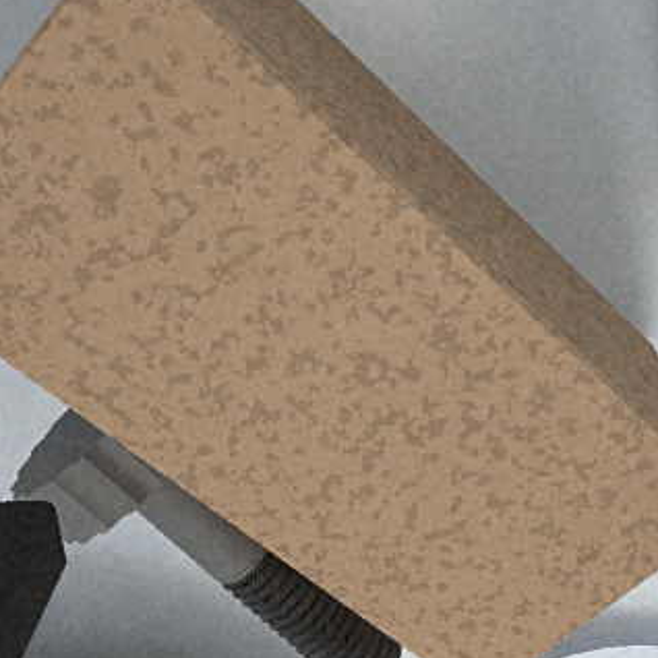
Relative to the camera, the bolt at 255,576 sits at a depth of 17 centimeters.
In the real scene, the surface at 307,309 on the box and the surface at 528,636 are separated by 6.3 centimeters, point to point.
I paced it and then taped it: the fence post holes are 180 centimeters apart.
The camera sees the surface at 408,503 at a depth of 13 centimeters.
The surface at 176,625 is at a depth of 21.1 centimeters.
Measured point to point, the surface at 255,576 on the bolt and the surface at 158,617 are 5.1 centimeters apart.
